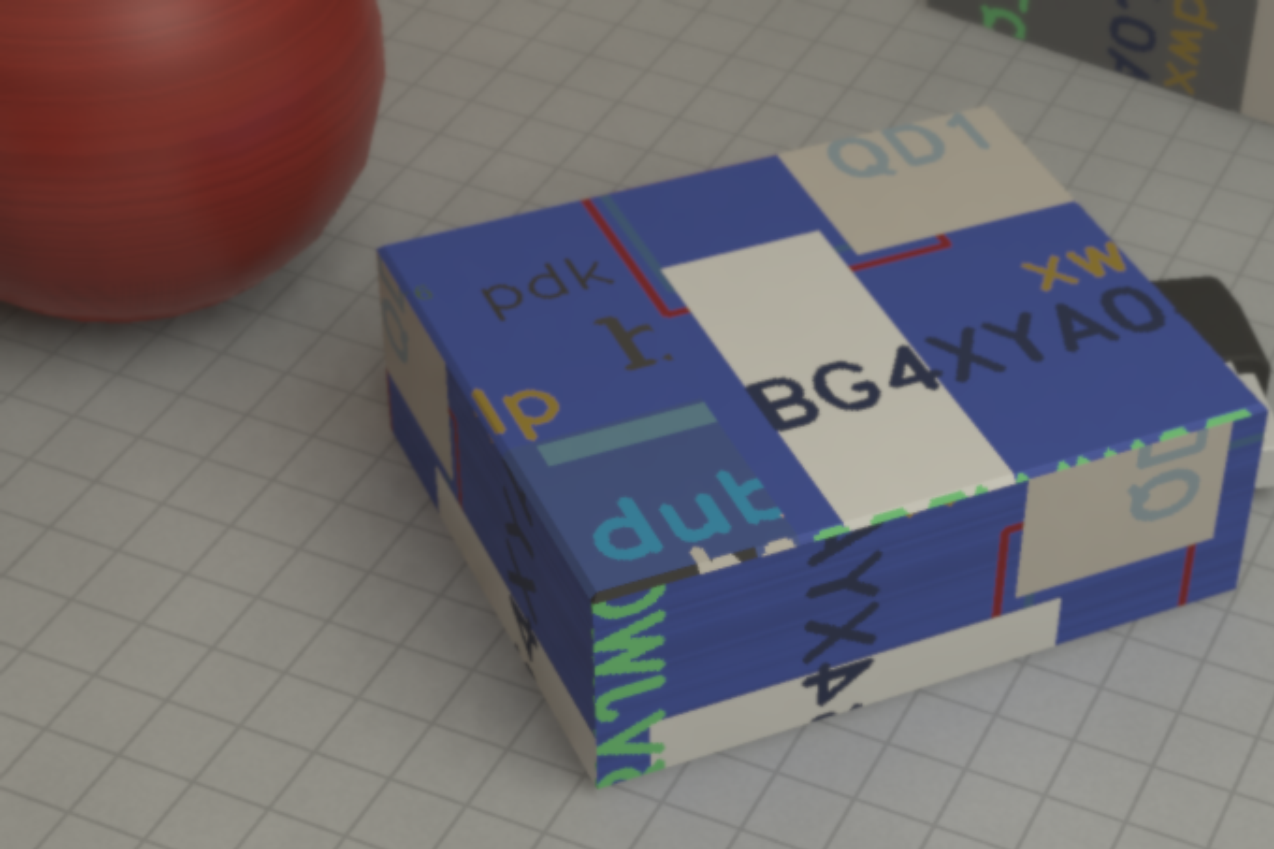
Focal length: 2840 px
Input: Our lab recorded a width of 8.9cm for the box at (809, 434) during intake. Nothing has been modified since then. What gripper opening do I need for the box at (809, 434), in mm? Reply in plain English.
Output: 89 millimetres wide.
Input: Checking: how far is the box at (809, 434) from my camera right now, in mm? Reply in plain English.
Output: It's 315 millimetres away.
